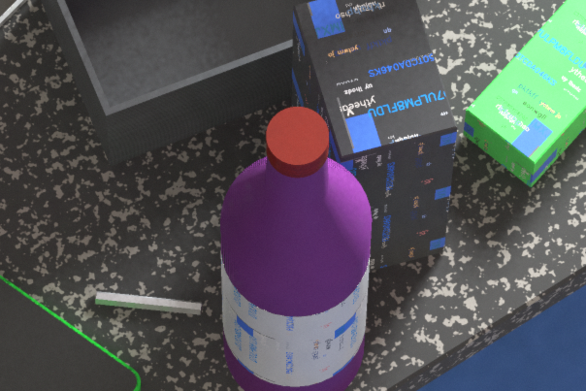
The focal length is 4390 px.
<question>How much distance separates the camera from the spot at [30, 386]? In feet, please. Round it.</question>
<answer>8ft</answer>
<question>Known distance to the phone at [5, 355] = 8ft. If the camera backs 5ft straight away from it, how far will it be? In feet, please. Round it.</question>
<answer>13ft</answer>
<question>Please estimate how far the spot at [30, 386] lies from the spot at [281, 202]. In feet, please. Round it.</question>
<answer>1ft</answer>
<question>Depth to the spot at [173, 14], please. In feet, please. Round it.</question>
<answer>8ft</answer>
